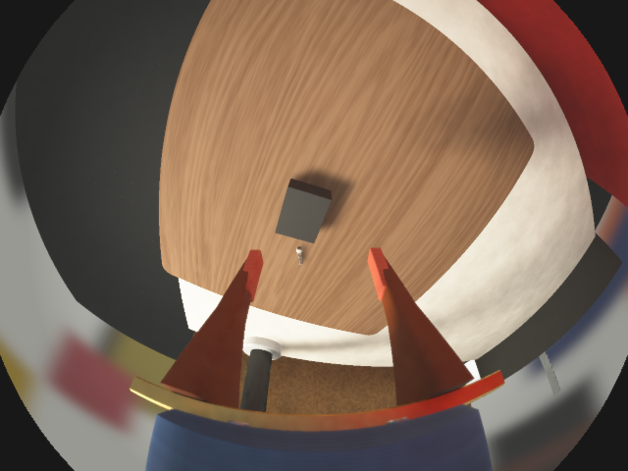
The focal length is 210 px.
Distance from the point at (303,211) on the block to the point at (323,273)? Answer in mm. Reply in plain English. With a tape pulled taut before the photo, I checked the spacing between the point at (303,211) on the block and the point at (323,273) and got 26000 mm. About 111 mm, going by the photo. Is 26000 mm a typo?
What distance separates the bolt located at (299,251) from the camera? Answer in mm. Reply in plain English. Maybe 248 mm.
